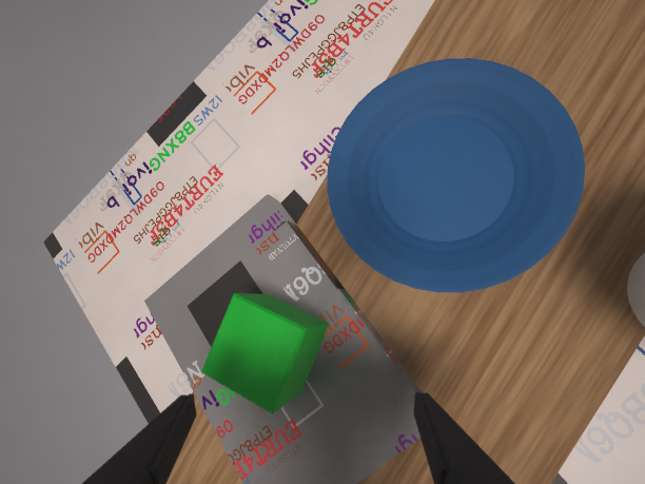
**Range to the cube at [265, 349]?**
193 mm

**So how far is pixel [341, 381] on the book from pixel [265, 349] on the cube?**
62 mm

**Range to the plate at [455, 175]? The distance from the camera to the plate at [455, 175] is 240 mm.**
240 mm

